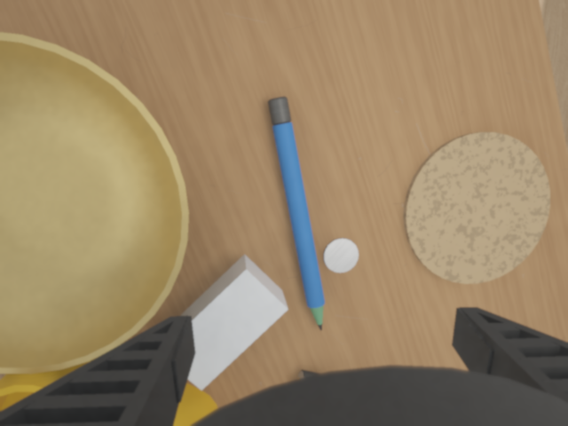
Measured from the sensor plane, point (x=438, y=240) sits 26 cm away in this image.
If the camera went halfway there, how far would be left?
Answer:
13 cm.
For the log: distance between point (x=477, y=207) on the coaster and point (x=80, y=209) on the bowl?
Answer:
24.4 cm.
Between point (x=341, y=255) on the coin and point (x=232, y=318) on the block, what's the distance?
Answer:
8 cm.
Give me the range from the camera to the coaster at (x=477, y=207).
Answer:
25.9 cm.
